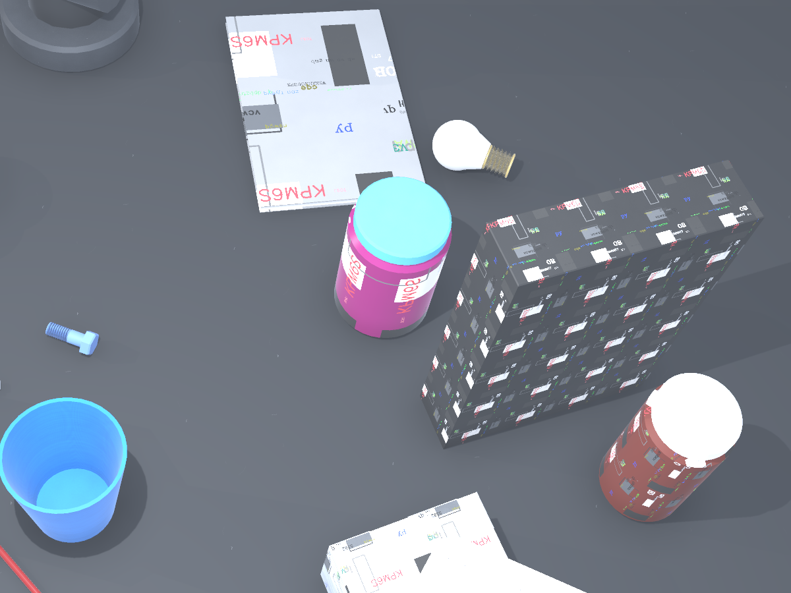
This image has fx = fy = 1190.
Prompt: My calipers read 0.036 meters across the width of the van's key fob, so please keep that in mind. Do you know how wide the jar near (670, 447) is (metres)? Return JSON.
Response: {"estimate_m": 0.073}

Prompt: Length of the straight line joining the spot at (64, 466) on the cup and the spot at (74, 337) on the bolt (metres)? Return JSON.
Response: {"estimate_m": 0.115}

